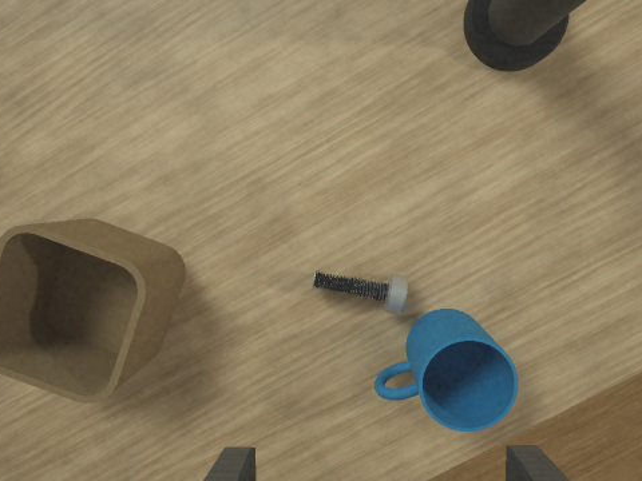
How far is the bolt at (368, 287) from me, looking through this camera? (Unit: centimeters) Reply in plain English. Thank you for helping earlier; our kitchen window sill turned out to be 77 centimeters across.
The distance between the lens and the bolt at (368, 287) is 41.4 centimeters.
